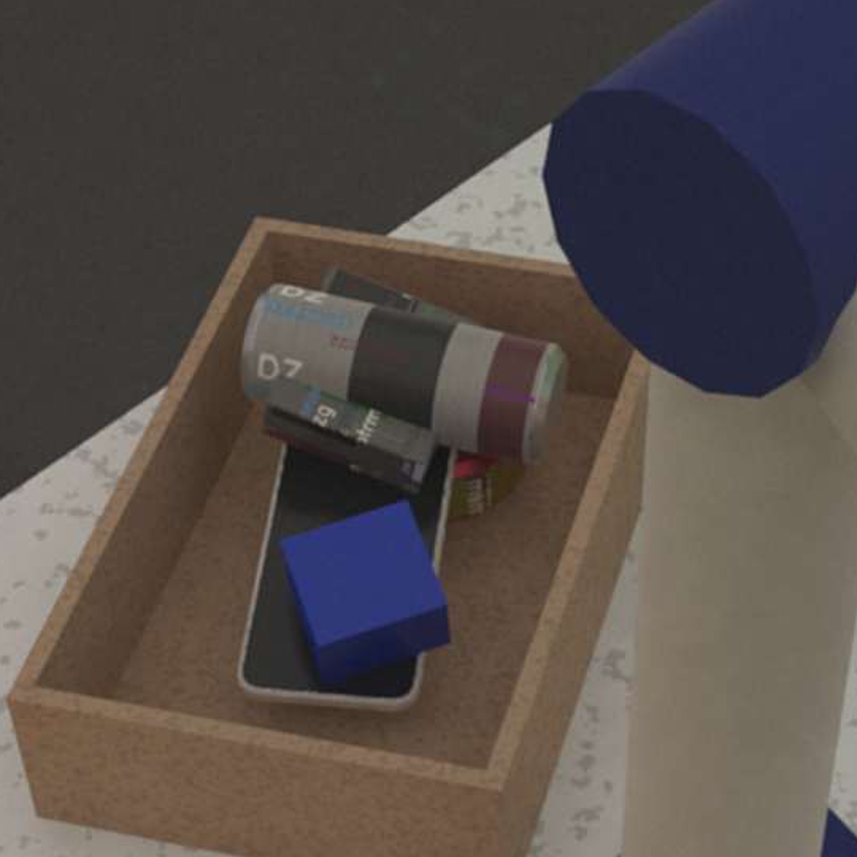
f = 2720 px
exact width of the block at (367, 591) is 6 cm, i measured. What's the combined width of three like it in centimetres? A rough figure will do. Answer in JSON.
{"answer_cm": 18}

